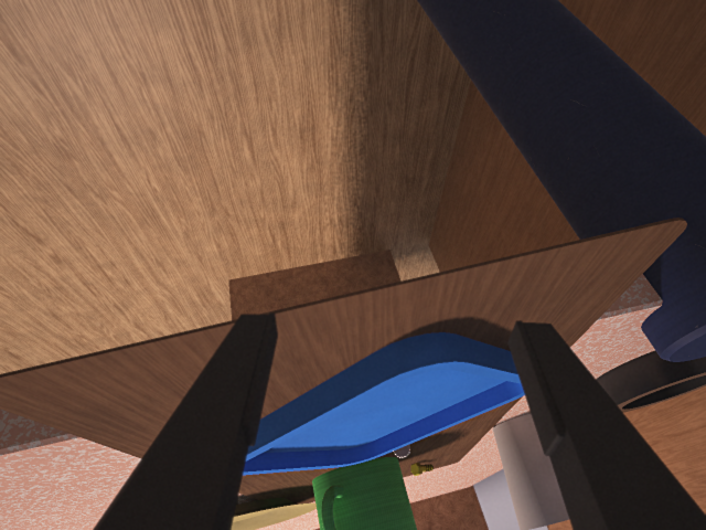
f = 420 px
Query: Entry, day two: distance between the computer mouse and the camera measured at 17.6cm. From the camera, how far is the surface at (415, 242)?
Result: 160.6cm
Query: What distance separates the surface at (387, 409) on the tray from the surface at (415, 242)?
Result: 138.4cm
